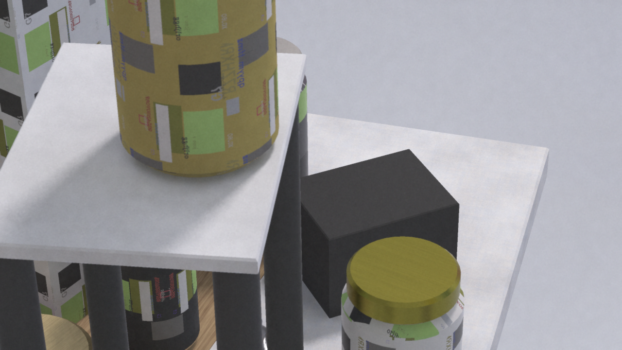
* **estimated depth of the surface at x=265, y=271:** 0.819 m
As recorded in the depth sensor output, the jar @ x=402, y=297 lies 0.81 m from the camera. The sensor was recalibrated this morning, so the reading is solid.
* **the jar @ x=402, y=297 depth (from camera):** 0.81 m
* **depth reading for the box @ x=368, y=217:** 0.993 m
